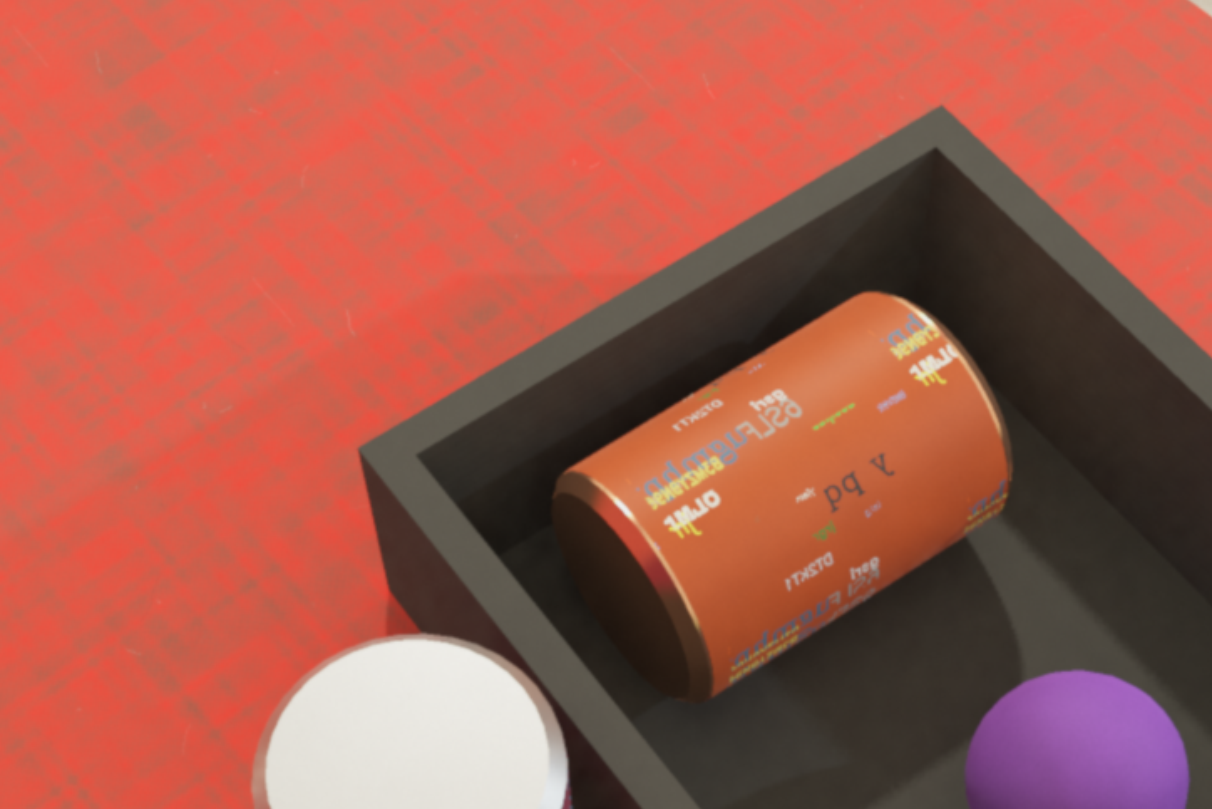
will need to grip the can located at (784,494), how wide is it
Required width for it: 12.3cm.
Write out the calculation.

Distance ≈ 61.1 cm
Edge pixels: (718, 380), (854, 605)
Size in the image = √((854 − 718)² + (605 − 380)²) = 263 px
Focal length ≈ 2250 px
Actual size = distance × size in the image ÷ focal length = 61.1 × 263 ÷ 2250 = 7.1 cm
